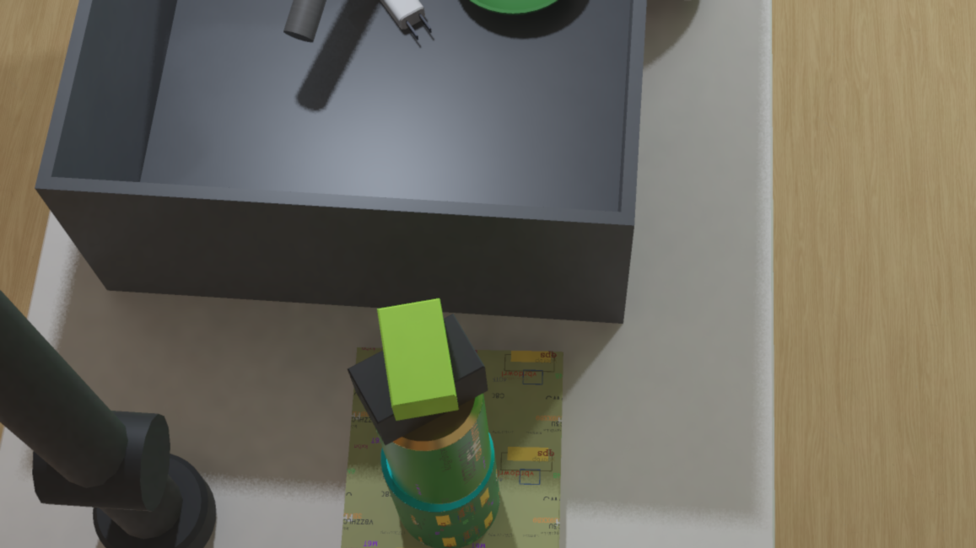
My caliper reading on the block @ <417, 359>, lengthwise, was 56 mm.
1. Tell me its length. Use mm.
The stated value is 56 mm.
